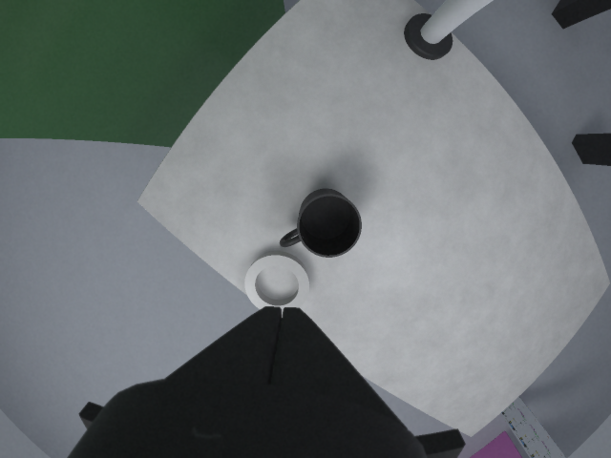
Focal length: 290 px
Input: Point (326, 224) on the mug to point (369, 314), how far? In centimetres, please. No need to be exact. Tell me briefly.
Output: Around 19cm, point to point.
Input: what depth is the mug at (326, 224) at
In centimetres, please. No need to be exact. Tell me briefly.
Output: Roughly 49cm from the viewpoint.
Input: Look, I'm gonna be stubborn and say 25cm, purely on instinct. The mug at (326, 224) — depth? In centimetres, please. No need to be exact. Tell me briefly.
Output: Estimated at 49cm.
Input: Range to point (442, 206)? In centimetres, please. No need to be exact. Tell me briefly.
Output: Close to 49cm.
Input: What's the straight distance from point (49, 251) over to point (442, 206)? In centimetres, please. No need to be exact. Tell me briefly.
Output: That's roughly 187cm.
